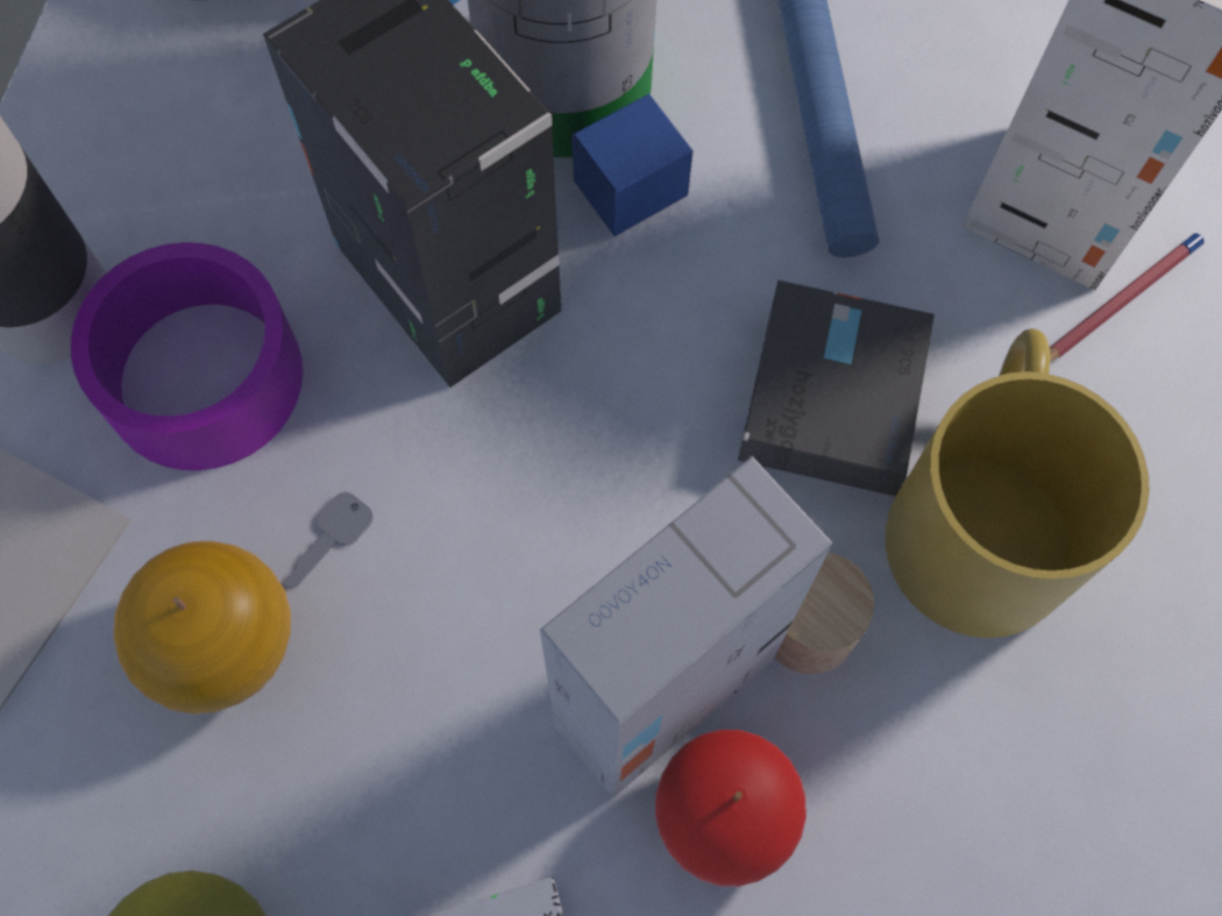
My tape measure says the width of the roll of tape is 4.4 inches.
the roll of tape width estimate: 4.4 inches
